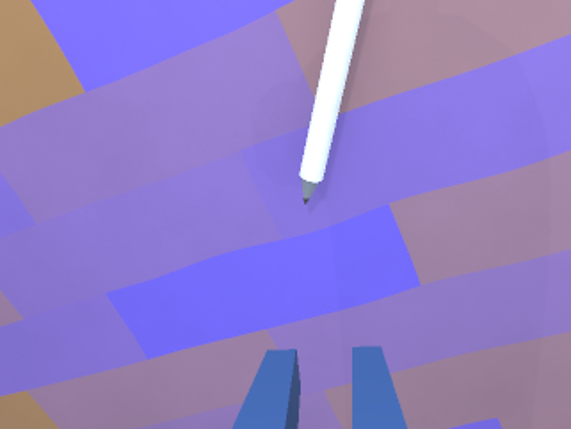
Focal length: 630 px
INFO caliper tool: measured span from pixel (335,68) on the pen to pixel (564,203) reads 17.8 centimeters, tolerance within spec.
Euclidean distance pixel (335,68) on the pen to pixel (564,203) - 17.8 centimeters
